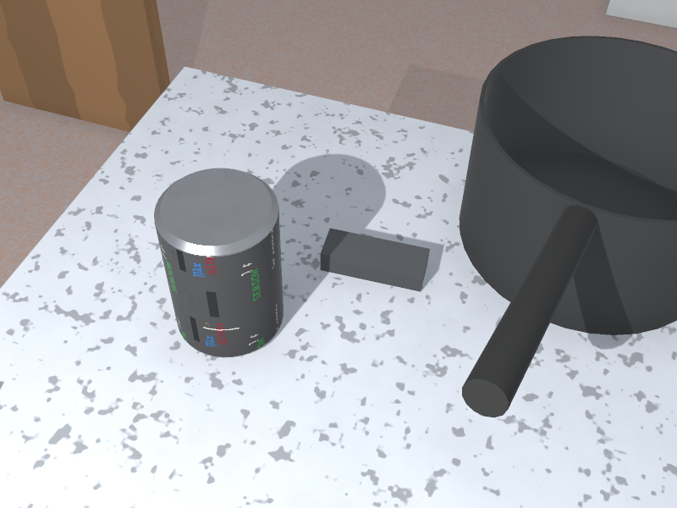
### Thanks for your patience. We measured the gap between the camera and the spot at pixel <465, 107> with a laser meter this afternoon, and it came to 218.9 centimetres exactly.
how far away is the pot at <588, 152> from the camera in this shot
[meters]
0.644

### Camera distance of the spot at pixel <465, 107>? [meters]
2.189

